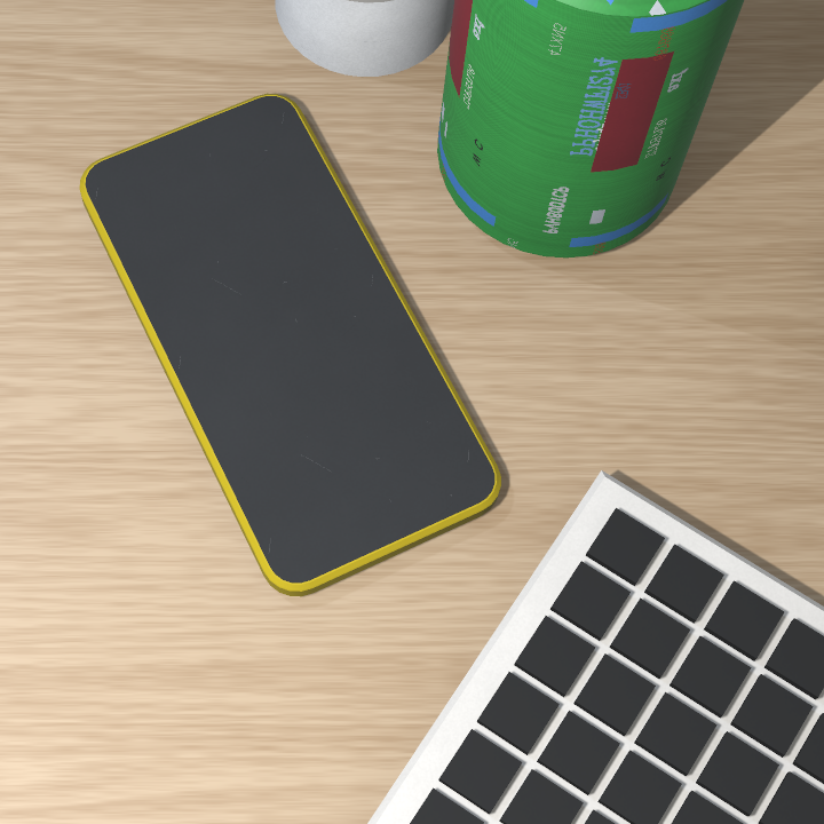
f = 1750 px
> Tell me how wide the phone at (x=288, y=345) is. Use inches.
3 inches, roughly.
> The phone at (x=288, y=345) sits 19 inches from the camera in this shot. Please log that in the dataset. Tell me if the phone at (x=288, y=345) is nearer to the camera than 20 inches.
Yes.
